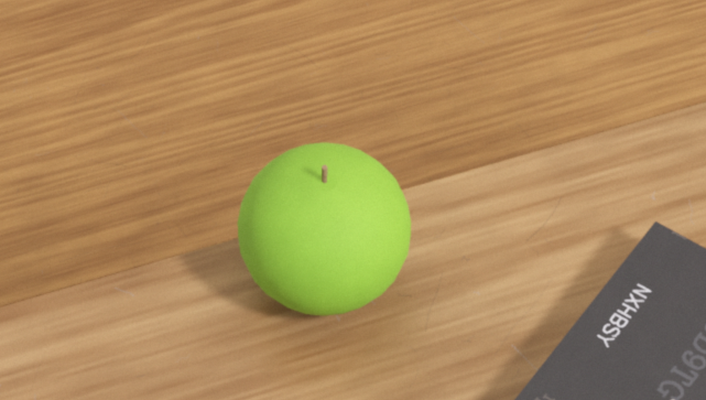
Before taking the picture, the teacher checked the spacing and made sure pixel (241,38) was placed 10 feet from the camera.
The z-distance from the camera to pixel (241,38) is 10 feet.
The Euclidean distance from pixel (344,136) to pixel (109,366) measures 4.5 feet.
